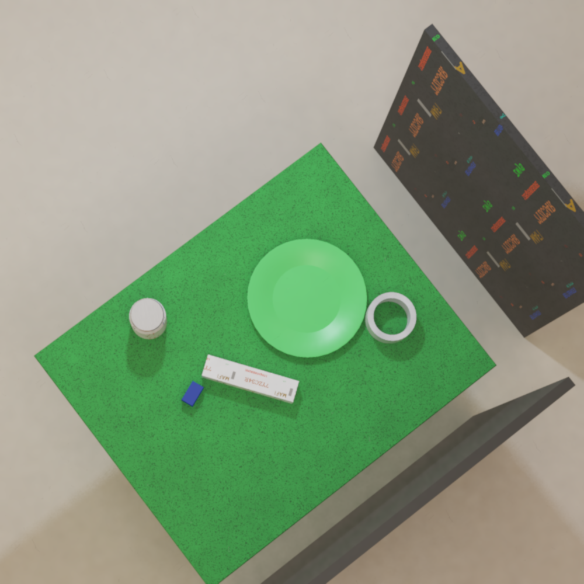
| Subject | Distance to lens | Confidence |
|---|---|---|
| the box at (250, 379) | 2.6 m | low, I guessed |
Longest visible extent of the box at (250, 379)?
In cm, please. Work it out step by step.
Depth ≈ 299.9 cm
Edges: (205, 366), (294, 392)
Apparent size = √((294 − 205)² + (392 − 366)²) = 93 px
Focal length ≈ 1490 px
Real size = depth × apparent size / focal length = 299.9 × 93 / 1490 = 18.7 cm
